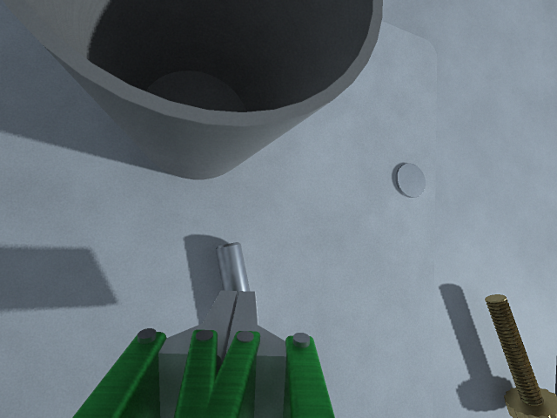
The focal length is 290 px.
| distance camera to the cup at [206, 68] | 15.4 centimetres. |
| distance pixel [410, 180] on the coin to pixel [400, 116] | 4.6 centimetres. |
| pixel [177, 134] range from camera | 6.8 centimetres. |
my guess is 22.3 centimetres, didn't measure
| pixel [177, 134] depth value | 6.8 centimetres. |
